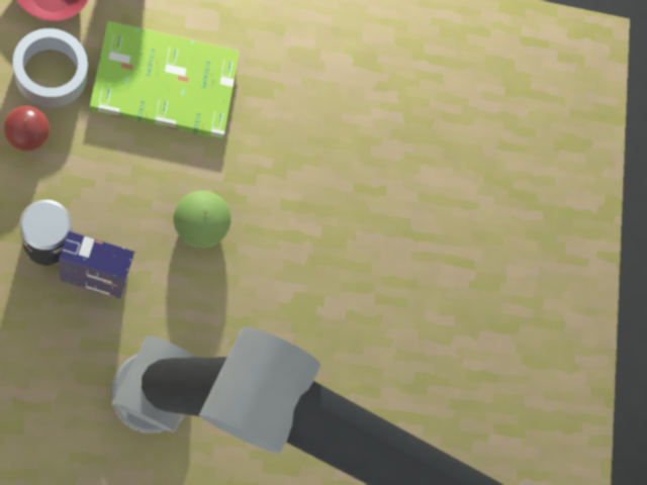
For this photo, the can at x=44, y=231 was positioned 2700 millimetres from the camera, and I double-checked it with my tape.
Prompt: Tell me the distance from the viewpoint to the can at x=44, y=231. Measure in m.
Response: Seen from the camera, the can at x=44, y=231 lies at a depth of 2.7 meters.

